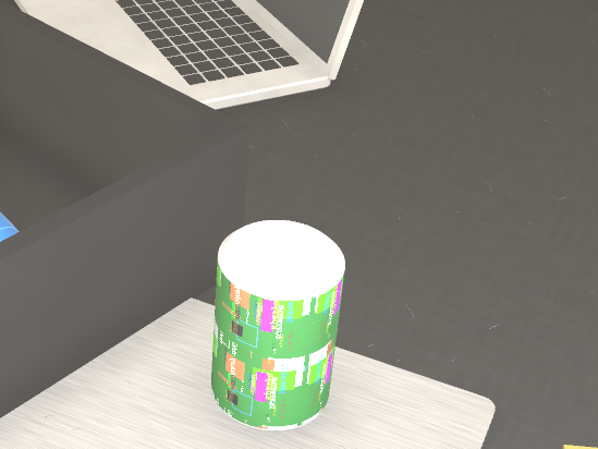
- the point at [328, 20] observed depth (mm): 1070
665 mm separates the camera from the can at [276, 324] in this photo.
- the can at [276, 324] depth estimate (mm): 665
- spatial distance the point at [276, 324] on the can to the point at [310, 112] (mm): 407
